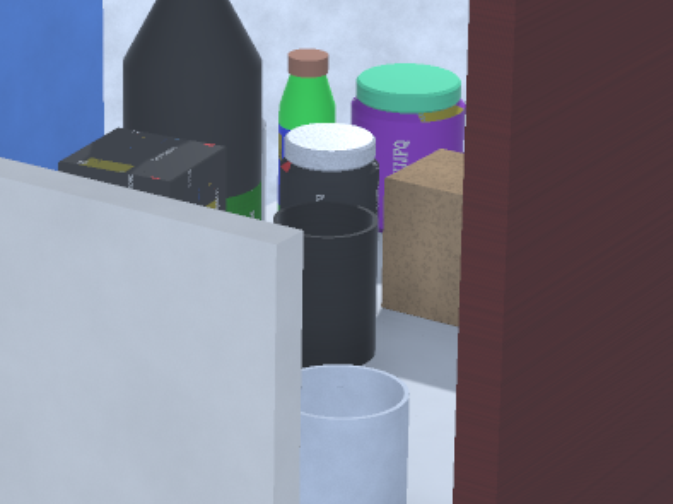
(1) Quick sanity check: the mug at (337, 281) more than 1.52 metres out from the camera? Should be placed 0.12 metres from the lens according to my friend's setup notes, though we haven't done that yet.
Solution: yes
